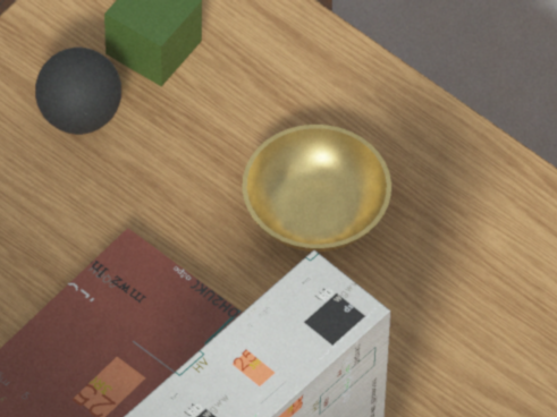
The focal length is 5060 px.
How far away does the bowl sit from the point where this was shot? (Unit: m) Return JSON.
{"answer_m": 3.28}

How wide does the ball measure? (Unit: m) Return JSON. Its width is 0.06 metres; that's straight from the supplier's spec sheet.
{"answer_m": 0.06}

